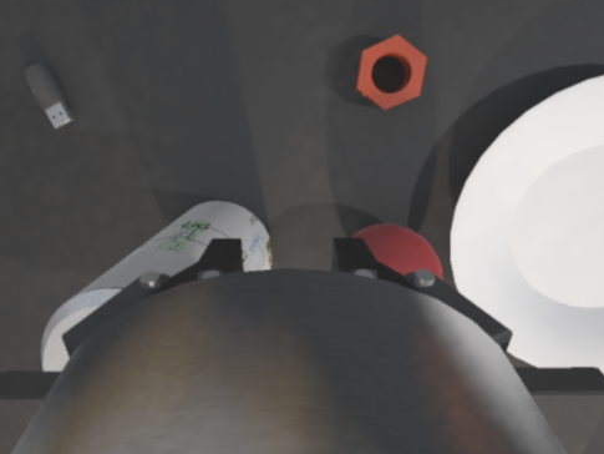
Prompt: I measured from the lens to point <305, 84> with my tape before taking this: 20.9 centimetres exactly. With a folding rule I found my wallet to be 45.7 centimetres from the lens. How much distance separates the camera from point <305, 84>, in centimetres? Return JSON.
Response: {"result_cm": 20.9}

